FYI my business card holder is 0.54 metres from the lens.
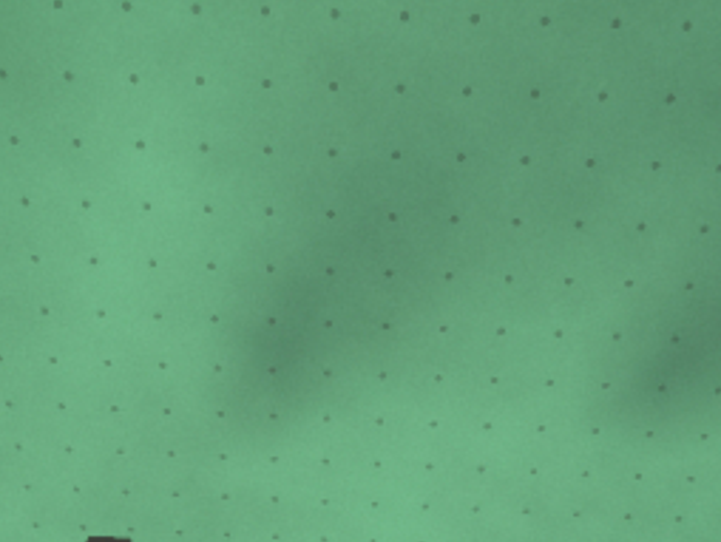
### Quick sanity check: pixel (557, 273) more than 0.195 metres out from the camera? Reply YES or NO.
NO

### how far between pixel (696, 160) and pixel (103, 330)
around 0.12 metres

